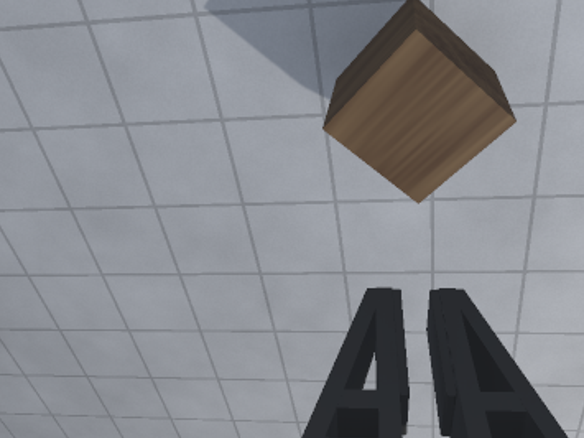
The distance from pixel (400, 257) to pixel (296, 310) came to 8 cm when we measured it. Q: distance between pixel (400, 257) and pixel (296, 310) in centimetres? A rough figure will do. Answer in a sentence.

Going straight from pixel (400, 257) to pixel (296, 310) covers 8 cm.

